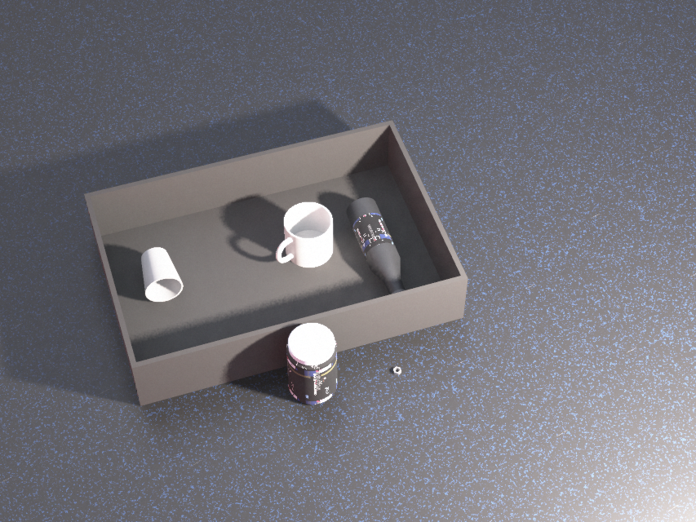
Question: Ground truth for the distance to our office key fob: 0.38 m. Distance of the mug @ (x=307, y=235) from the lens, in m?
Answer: Around 2.55 m.

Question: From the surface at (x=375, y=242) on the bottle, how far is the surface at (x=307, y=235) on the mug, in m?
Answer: Around 0.15 m, point to point.

